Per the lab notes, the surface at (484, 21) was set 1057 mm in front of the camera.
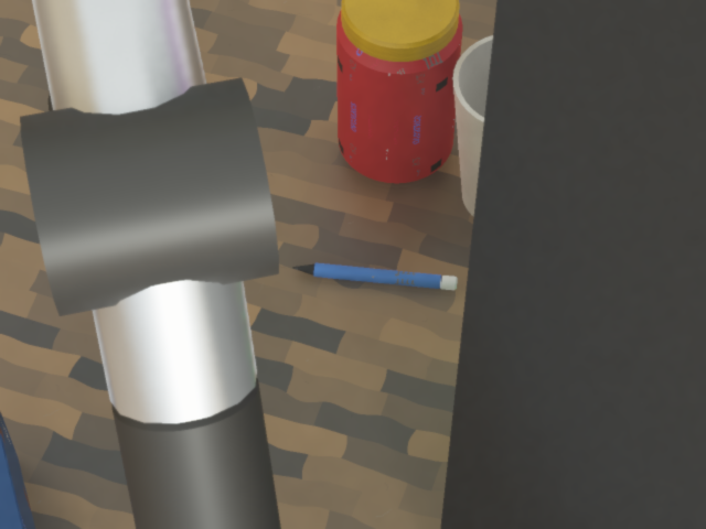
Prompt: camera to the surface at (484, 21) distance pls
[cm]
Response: That's given as 105.7 cm.

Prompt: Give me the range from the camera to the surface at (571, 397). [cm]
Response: It's 55.6 cm away.

